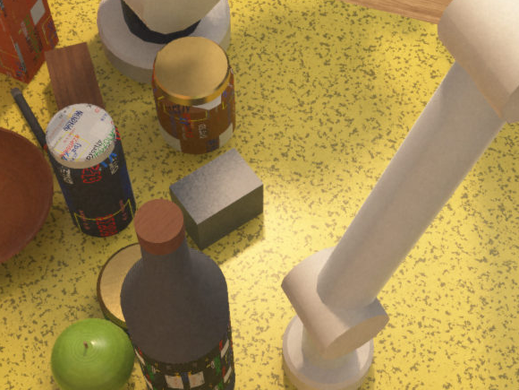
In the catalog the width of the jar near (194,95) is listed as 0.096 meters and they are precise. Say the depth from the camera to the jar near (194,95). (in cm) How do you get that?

True size = 9.6 cm, as given
Edge pixels: (154, 99), (234, 91)
Size in pixels = sqrt((234 - 154)**2 + (99 - 91)**2) = 80 px
Focal length ~ 1000 px
Distance from the camera = focal length * true size / size in pixels = 1000 * 9.6 / 80 = 120.0 cm
